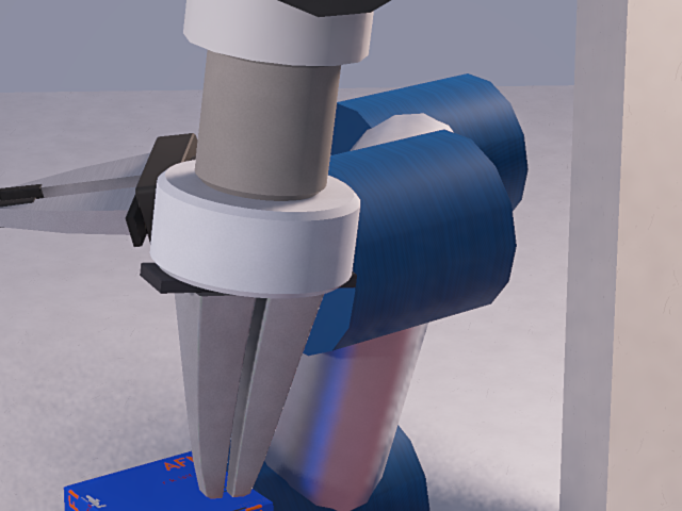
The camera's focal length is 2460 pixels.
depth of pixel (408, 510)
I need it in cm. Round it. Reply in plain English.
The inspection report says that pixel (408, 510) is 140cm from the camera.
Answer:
Based on your figure, 140cm.
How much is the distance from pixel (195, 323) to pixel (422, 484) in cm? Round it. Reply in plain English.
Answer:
I get 43cm.
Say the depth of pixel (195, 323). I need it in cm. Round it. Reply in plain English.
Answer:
The depth is 100cm.
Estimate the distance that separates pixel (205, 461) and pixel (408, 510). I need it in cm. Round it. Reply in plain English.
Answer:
I get 39cm.
